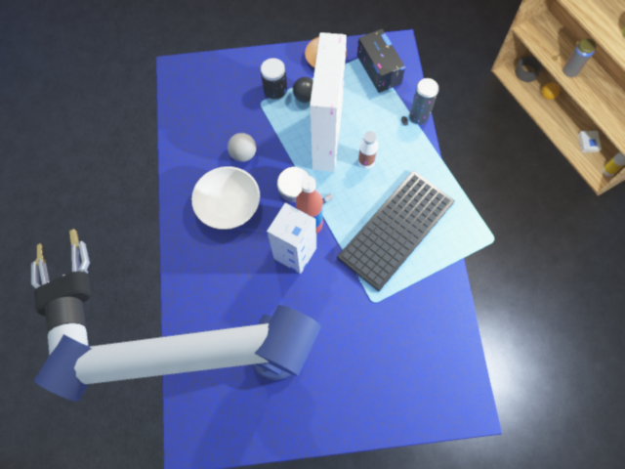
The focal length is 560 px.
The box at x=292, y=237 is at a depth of 115.9 cm.
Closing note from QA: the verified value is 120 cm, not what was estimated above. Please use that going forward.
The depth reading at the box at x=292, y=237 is 120 cm.
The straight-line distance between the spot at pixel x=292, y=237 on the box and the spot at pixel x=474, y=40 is 185.4 cm.
